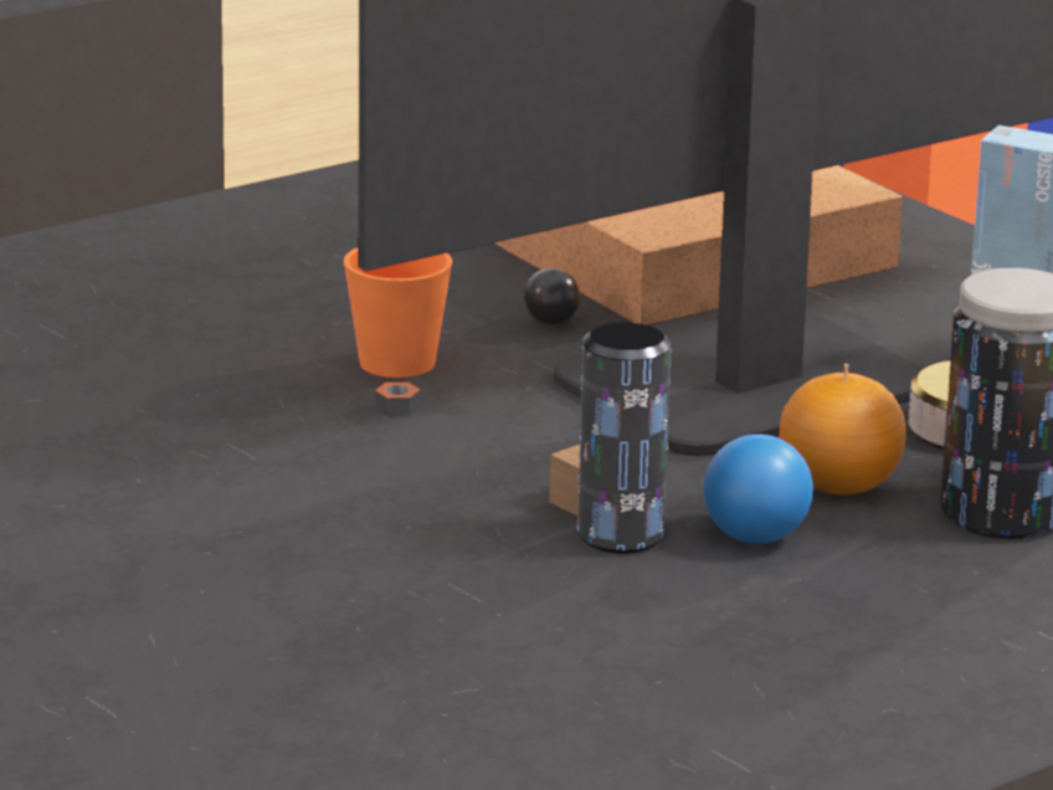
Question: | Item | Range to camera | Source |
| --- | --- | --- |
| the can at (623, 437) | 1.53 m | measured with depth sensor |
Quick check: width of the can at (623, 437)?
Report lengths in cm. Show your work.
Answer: Distance = 153.0 cm (your figure)
Endpoints: (579, 436), (666, 439)
Span in the image = sqrt((666 - 579)**2 + (439 - 436)**2) = 87 px
Focal length ~ 3440 px
Real span = distance * span in the image / focal length = 153.0 * 87 / 3440 = 3.9 cm
